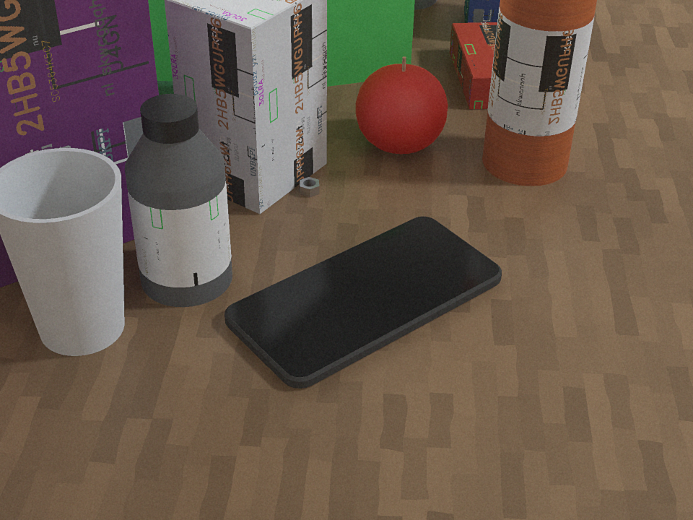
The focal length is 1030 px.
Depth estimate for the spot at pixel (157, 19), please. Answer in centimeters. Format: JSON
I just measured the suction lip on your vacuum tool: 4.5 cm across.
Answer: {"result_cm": 73.6}
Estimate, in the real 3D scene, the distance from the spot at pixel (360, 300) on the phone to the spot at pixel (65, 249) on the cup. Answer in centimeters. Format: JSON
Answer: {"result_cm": 17.1}
